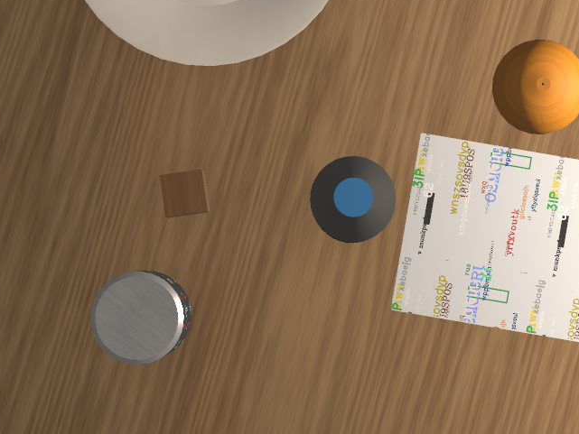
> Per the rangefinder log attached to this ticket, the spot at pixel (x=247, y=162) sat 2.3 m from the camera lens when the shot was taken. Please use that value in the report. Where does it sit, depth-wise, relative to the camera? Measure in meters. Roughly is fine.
2.3 m, as you mentioned.
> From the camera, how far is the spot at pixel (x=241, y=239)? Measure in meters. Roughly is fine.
It's 2.3 m away.
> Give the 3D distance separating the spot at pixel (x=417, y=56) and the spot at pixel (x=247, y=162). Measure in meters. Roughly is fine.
I get 0.2 m.
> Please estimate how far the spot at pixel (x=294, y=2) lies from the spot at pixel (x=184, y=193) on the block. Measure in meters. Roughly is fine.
Straight line: 0.2 m.
